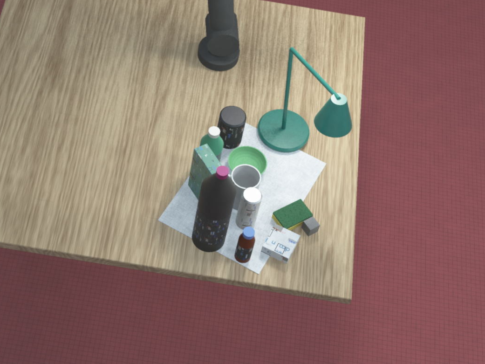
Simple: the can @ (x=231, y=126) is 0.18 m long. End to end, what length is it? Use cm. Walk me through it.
Physical size ≈ 18.0 cm, as given
Answer: 18.0 cm
